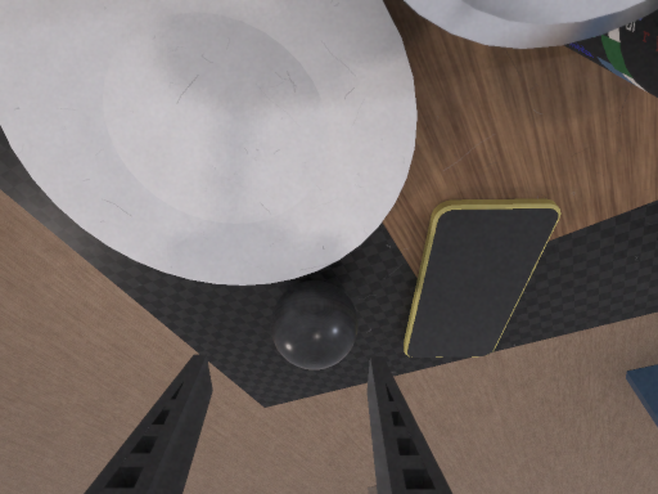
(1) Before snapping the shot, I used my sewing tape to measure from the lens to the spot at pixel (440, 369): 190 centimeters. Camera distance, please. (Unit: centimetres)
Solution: 190
